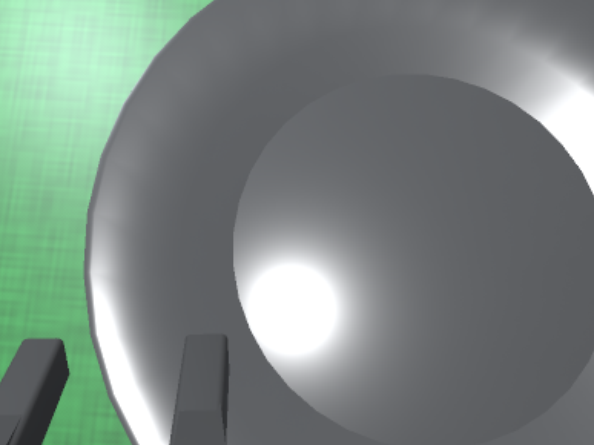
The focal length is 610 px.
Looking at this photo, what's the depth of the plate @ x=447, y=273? 25 cm
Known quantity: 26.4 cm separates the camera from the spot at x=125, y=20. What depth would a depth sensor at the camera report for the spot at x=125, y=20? 26.4 cm
